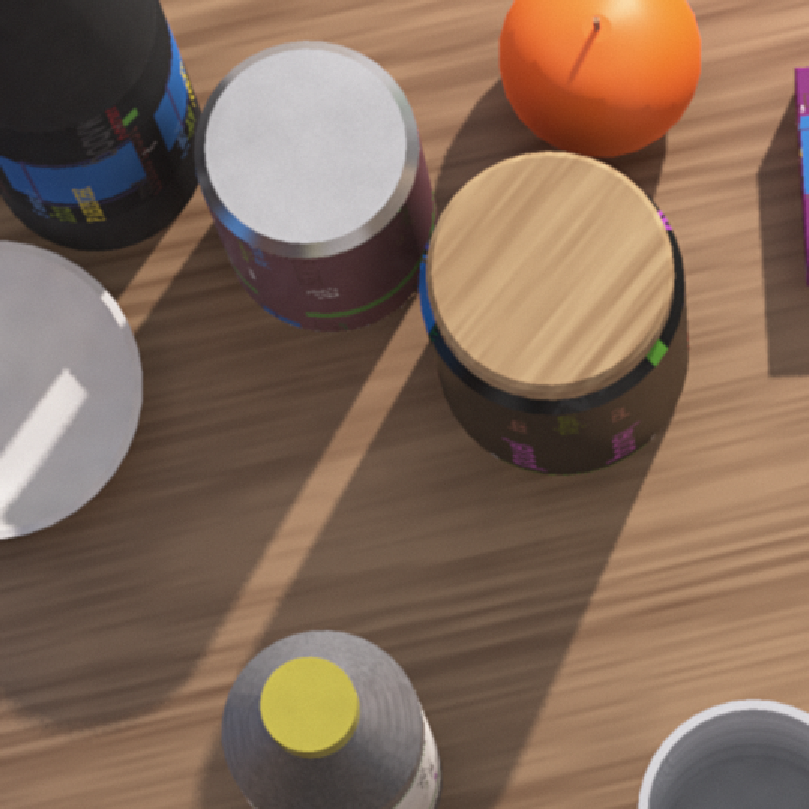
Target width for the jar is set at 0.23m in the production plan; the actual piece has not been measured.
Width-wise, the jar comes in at 0.08m.
